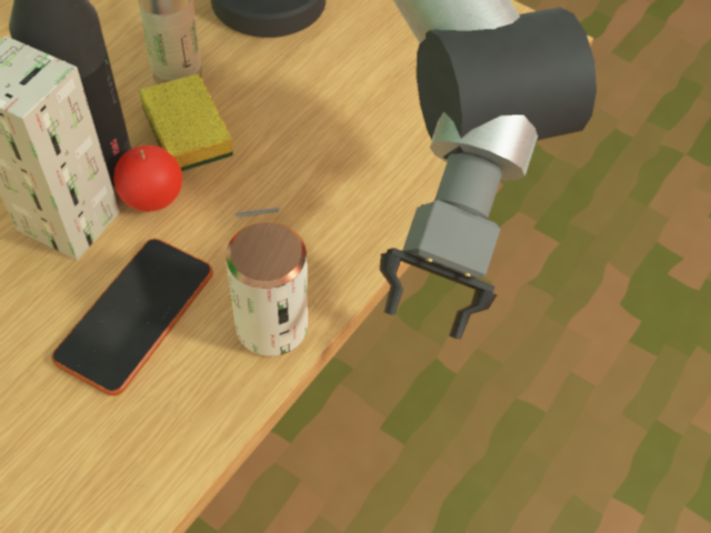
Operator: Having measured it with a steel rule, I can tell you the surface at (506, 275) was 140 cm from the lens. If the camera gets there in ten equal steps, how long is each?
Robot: 14 cm
